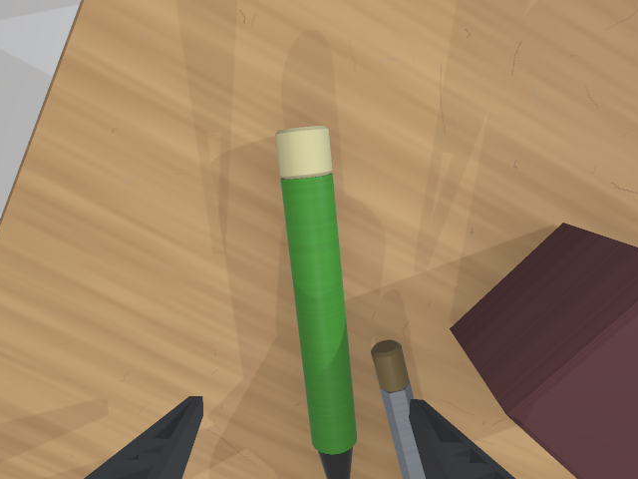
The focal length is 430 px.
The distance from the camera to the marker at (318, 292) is 126 mm.
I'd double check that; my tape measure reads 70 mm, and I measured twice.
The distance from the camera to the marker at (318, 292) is 70 mm.
